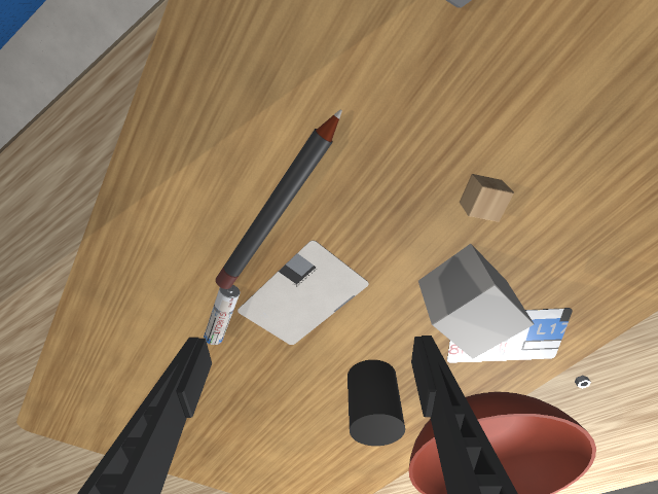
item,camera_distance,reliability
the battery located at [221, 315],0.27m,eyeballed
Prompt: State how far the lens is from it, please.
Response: 0.259m.

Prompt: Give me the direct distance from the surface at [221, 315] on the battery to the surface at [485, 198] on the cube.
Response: 0.186m.

